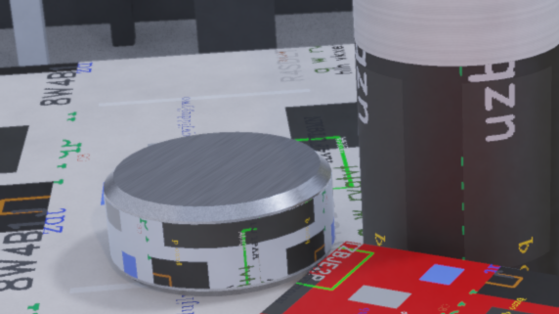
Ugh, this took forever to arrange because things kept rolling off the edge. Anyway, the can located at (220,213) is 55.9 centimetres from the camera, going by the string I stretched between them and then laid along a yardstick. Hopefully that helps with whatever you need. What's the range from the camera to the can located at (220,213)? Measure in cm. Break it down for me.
Distance ≈ 55.9 cm (from the question)
Answer: 55.9 cm
